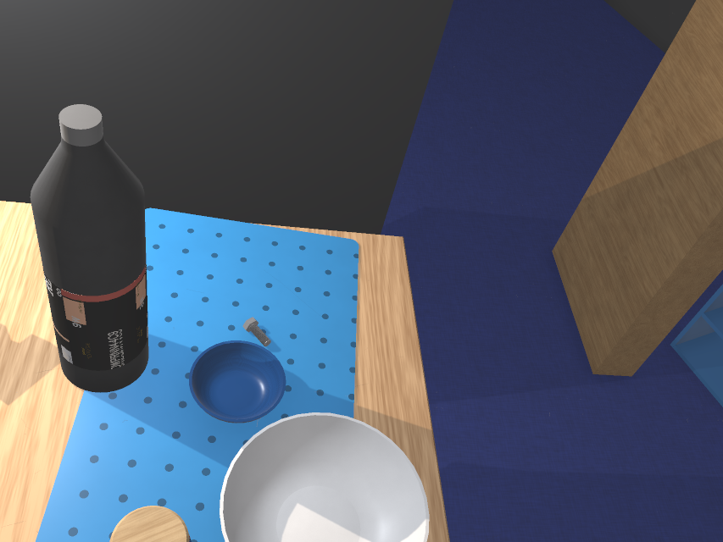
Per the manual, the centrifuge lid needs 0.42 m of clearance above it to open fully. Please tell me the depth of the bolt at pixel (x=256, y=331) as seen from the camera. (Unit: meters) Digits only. 0.808
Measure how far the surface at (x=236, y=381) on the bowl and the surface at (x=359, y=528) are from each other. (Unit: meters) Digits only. 0.198
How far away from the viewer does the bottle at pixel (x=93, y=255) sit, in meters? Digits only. 0.585
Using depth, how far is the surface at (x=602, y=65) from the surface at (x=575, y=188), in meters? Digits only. 0.834
